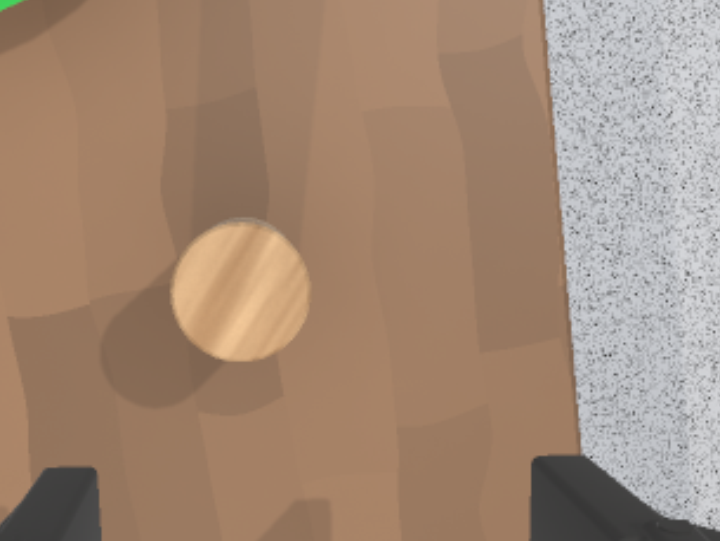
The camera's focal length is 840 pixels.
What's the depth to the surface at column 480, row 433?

24.6 centimetres

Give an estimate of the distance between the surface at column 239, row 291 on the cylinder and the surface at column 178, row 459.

8.1 centimetres

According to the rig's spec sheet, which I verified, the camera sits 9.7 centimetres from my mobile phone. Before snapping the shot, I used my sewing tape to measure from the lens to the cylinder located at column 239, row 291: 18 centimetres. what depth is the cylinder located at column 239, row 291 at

18 centimetres

